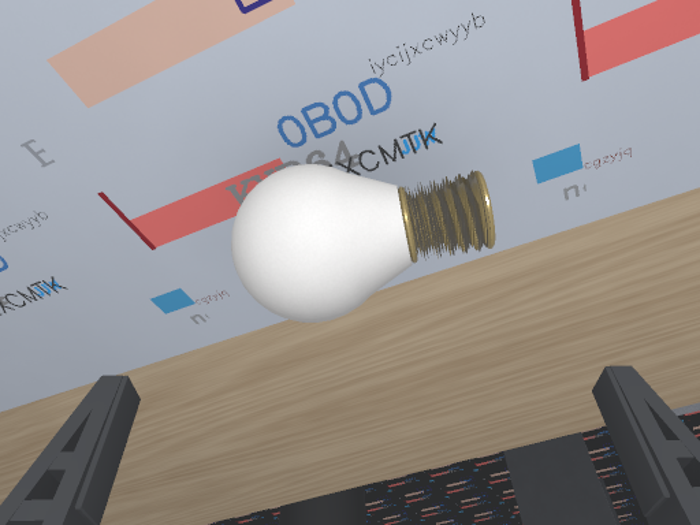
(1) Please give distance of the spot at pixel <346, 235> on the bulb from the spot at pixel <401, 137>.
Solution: 4.7 cm.
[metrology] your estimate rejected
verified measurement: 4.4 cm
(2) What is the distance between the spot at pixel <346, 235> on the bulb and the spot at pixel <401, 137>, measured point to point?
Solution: 4.4 cm.
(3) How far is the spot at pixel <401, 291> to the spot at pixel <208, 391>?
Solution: 11.7 cm.
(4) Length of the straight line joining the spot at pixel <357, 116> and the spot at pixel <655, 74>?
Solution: 8.8 cm.
